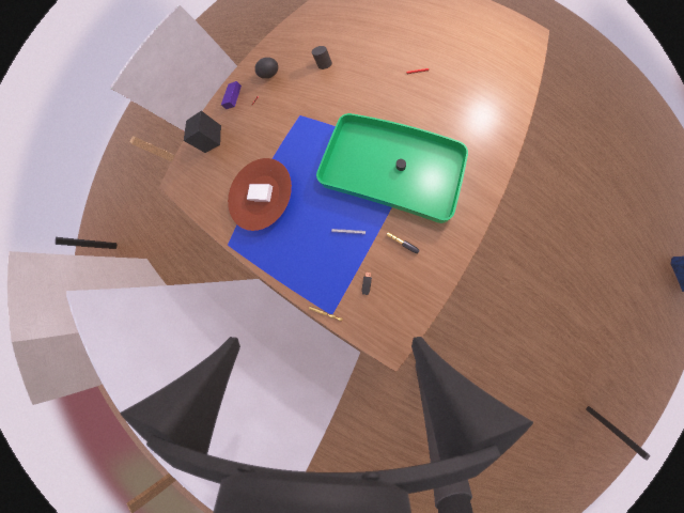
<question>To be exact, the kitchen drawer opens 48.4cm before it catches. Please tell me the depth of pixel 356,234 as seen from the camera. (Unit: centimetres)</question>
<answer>Approximately 38.5 cm.</answer>
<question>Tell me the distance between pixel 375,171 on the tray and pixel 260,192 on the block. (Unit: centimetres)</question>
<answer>Approximately 20.9 cm.</answer>
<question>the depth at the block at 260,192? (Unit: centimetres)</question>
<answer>Approximately 40.6 cm.</answer>
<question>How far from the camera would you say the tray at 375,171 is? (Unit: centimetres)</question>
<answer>Approximately 37.9 cm.</answer>
